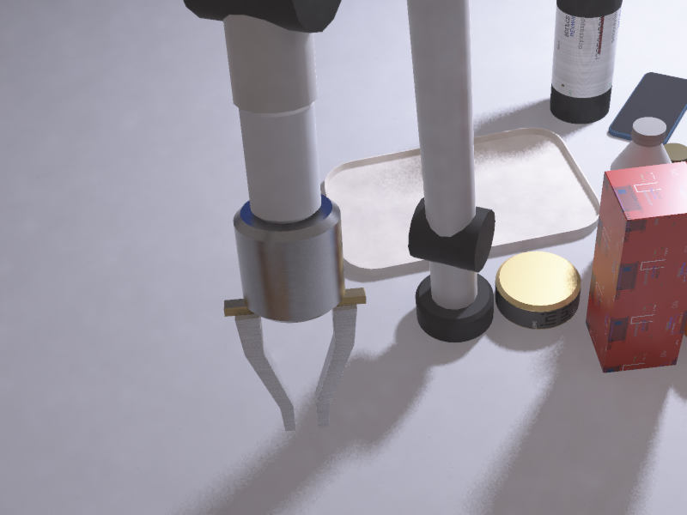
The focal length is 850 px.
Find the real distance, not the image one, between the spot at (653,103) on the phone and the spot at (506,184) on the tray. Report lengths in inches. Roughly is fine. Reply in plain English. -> They're about 10 inches apart.
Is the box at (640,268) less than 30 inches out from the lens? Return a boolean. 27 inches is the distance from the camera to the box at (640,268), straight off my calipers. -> true
